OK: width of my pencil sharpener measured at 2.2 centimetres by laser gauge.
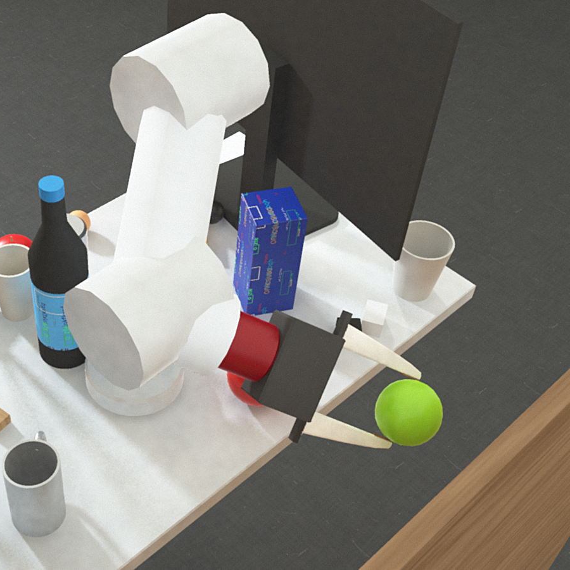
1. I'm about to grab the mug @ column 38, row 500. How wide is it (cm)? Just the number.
6.4
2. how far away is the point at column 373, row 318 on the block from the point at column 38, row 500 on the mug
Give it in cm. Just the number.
56.1
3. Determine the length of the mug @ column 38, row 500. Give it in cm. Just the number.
12.1
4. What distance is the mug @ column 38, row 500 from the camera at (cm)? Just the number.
106.2
